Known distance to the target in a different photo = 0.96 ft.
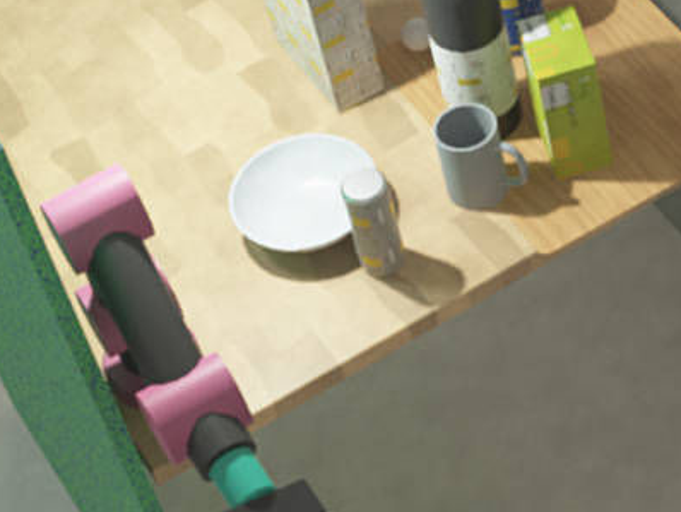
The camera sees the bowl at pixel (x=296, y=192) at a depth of 9.8 ft.
